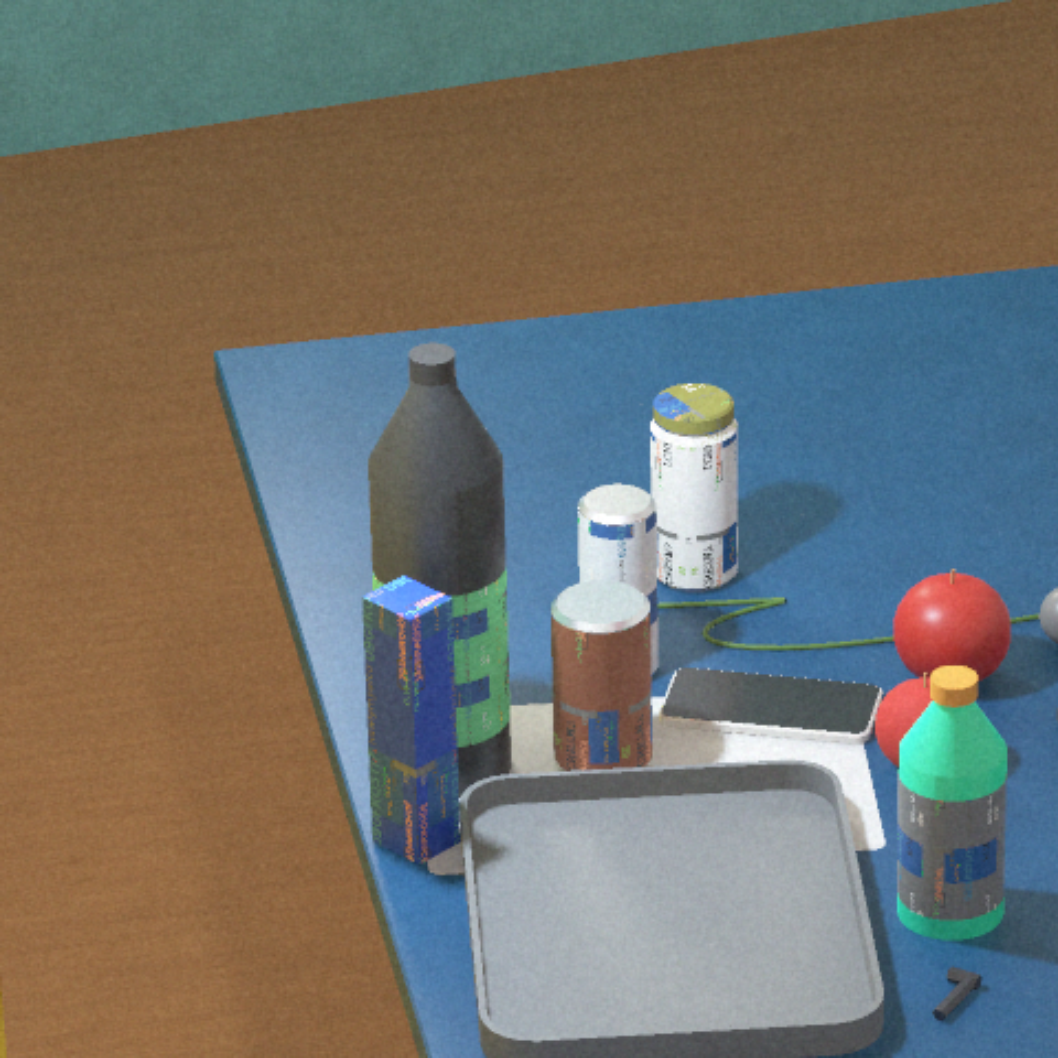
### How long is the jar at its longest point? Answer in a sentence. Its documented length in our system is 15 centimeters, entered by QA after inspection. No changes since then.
The true length of the jar, not its pixel size, is 15 centimeters.

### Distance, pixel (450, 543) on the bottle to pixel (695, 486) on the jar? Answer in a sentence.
The 3D distance between pixel (450, 543) on the bottle and pixel (695, 486) on the jar comes to 33 centimeters.

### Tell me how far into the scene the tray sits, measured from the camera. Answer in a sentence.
The tray has a depth from the camera of 378 centimeters.

